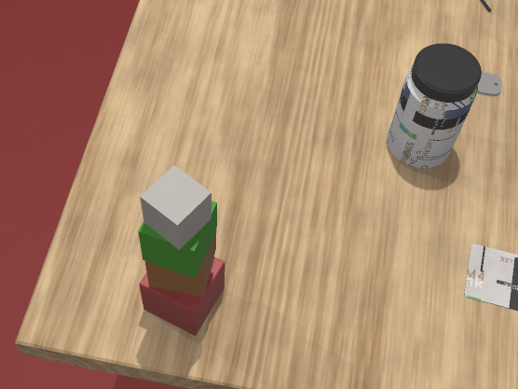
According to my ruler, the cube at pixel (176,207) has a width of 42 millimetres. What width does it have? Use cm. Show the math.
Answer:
True size = 4.2 cm, as given
There's nothing to calculate: the width is 4.2 cm.
